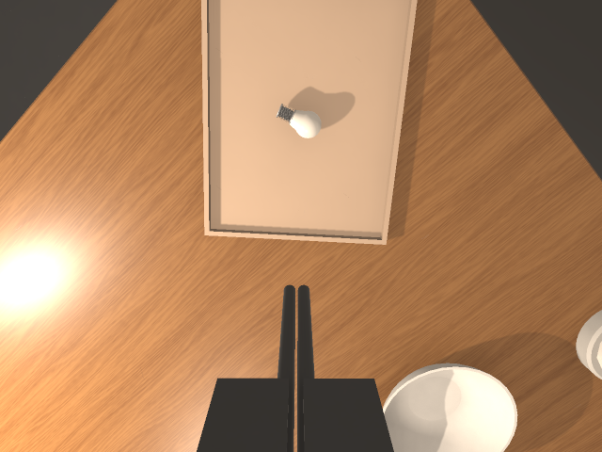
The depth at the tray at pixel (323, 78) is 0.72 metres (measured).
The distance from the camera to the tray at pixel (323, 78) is 0.72 metres.
